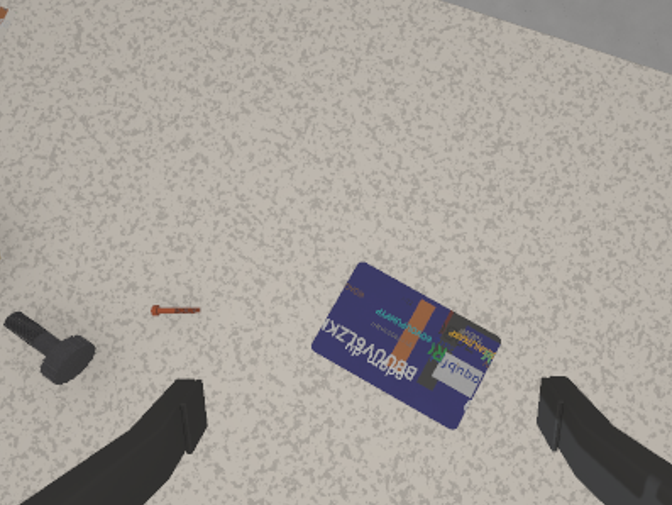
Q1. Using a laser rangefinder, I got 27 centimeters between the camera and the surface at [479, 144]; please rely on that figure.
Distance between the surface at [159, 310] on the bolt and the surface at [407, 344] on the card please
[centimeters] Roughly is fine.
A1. 13 centimeters

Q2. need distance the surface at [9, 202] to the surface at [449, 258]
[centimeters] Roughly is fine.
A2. 24 centimeters

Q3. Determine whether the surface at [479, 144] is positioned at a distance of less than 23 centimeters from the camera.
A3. No

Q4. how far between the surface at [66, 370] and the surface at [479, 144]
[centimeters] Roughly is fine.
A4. 24 centimeters

